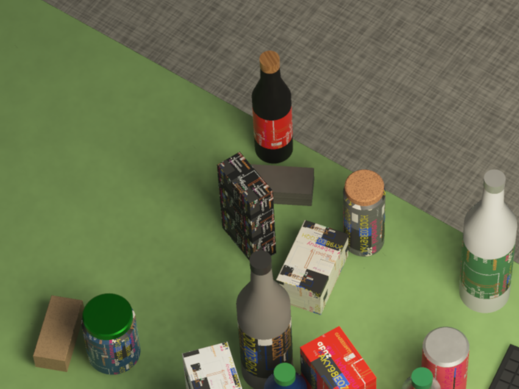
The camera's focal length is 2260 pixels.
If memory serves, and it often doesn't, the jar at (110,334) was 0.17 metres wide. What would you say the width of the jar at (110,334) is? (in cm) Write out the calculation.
Depth ≈ 324.0 cm
Edges: (84, 338), (136, 329)
Apparent span = sqrt((136 - 84)^2 + (338 - 329)^2) = 53 px
Real span = depth * apparent span / focal length = 324.0 * 53 / 2260 = 7.6 cm
